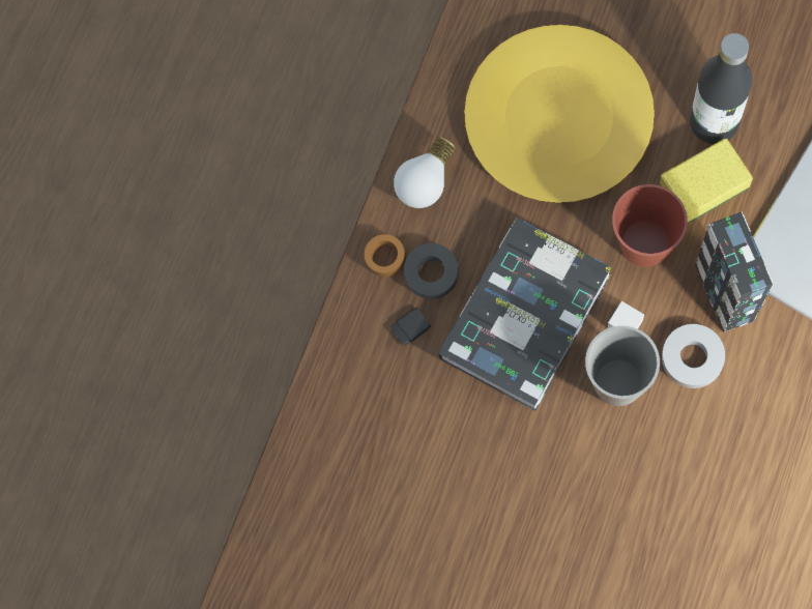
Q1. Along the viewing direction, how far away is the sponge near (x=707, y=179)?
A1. About 1.85 meters

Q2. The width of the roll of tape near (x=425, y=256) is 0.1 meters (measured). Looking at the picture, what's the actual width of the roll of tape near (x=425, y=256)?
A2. 0.1 meters

